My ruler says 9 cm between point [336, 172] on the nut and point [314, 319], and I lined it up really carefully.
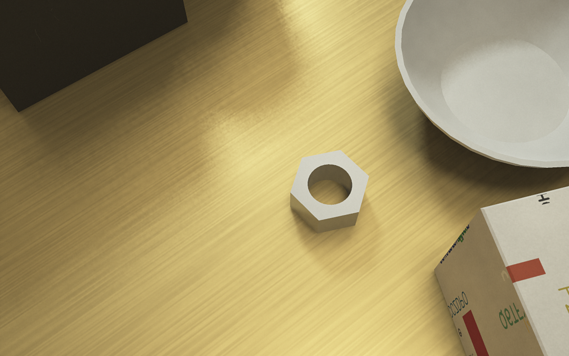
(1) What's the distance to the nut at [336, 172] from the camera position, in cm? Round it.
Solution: 37 cm.
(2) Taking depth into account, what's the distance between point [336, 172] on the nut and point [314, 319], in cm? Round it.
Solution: 9 cm.
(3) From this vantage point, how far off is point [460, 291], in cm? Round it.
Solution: 32 cm.
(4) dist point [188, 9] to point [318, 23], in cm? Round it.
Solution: 10 cm.
